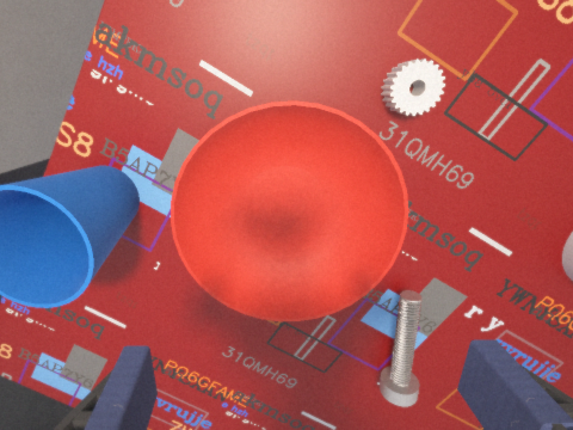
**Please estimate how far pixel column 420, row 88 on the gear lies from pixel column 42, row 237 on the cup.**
approx. 12.8 in

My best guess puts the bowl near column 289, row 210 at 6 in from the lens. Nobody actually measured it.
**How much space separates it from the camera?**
approx. 12.3 in

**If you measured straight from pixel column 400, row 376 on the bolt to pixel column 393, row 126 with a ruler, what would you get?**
approx. 10 in

